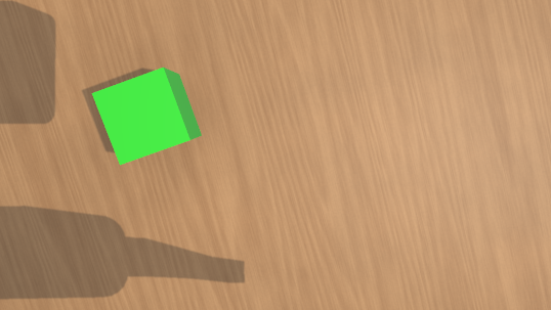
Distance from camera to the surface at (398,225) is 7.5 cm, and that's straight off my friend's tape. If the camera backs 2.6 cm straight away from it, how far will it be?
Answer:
10.1 cm
